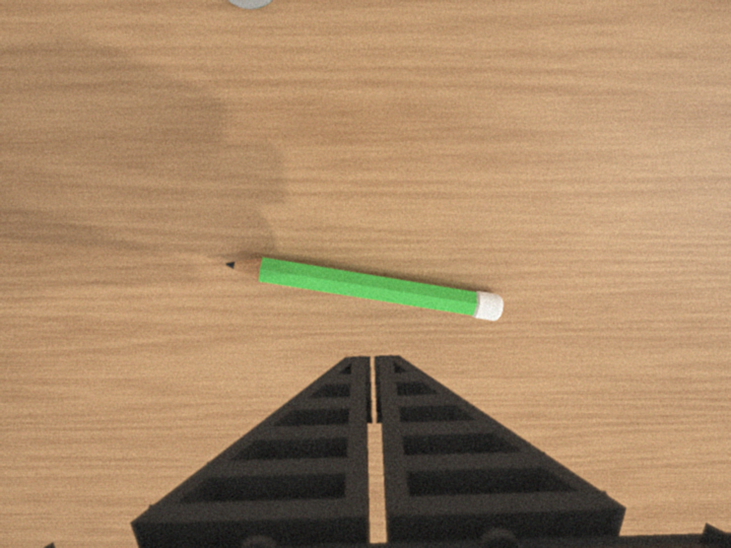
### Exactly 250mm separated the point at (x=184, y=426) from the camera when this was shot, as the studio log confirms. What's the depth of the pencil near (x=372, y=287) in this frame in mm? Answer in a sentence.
The camera is separated from the pencil near (x=372, y=287) by 206mm.

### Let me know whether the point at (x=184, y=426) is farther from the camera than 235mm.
yes

